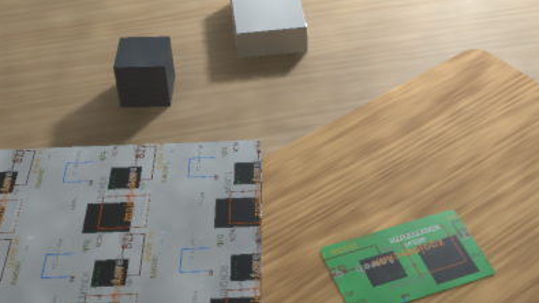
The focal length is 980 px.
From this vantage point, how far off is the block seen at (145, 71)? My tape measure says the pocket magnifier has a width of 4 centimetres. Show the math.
Physical size ≈ 4.0 cm
Opposite edges: (113, 72), (173, 72)
Apparent size = 173 - 113 = 60 px
Distance = focal length · physical size / apparent size = 980 · 4.0 / 60 = 65.3 cm
